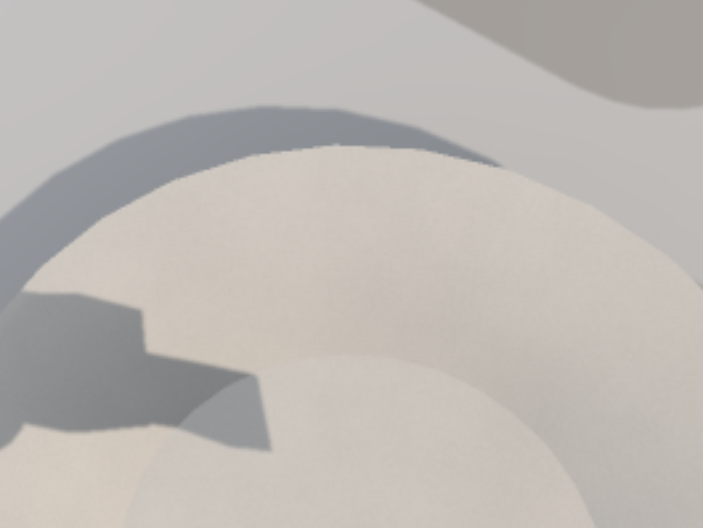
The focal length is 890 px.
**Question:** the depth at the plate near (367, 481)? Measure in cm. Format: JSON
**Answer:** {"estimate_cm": 16.4}

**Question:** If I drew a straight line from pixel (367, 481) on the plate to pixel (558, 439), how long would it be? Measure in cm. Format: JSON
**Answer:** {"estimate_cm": 3.6}

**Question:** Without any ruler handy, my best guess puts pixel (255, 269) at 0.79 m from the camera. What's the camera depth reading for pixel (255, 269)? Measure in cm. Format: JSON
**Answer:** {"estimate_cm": 15.9}

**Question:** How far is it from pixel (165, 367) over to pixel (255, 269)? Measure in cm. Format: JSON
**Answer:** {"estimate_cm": 2.6}

